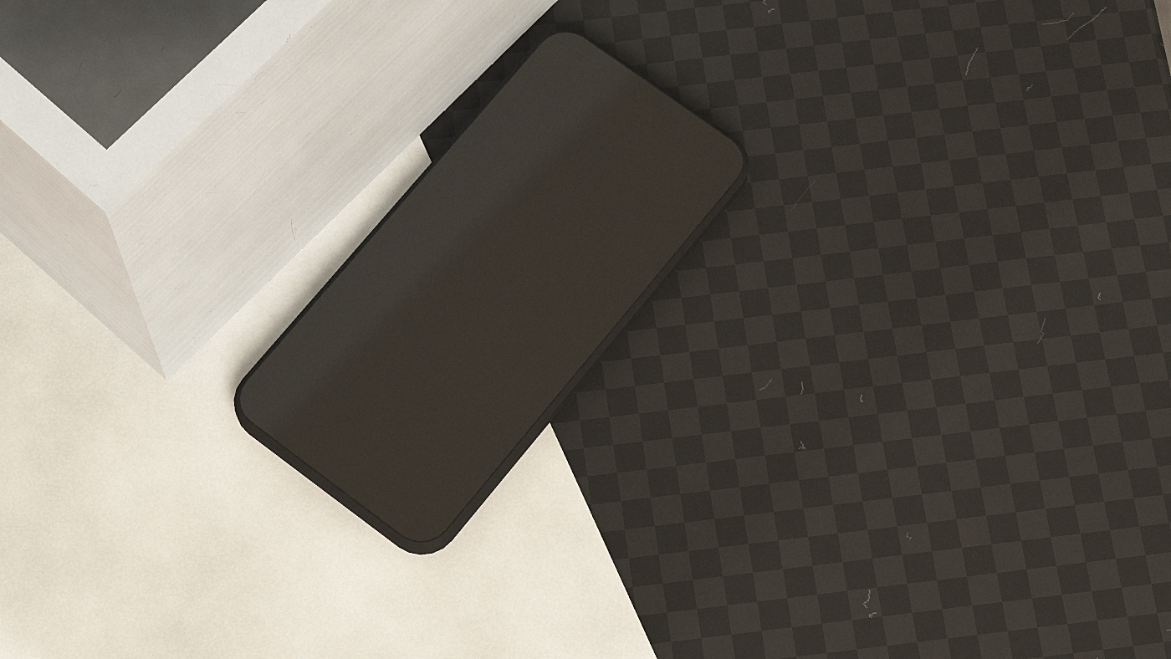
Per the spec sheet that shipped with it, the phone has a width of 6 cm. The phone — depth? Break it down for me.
True size = 6.0 cm (your figure)
Edges: (394, 205), (592, 369)
Size in pixels = √((592 − 394)² + (369 − 205)²) = 257 px
Focal length ≈ 2900 px
Distance = focal length × true size ÷ size in pixels = 2900 × 6.0 ÷ 257 = 67.7 cm
